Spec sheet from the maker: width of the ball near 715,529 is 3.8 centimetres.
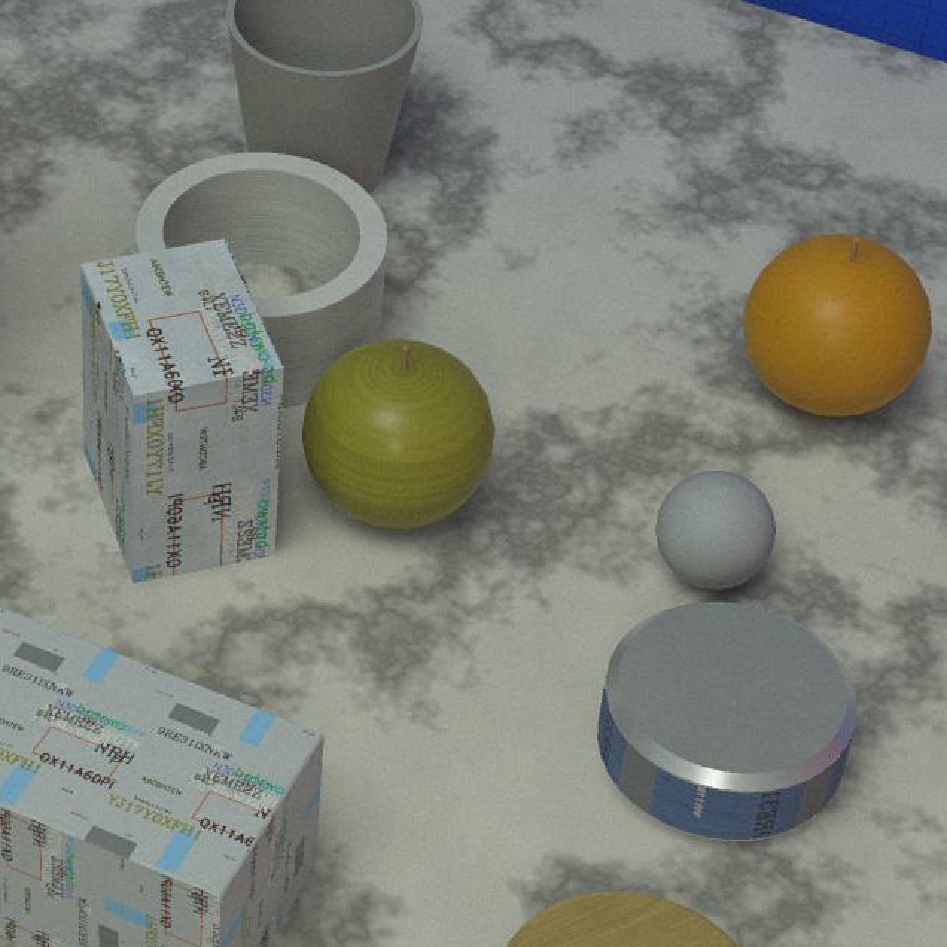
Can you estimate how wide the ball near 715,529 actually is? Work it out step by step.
Physical size ≈ 3.8 cm (your figure)
So the width is 3.8 cm.
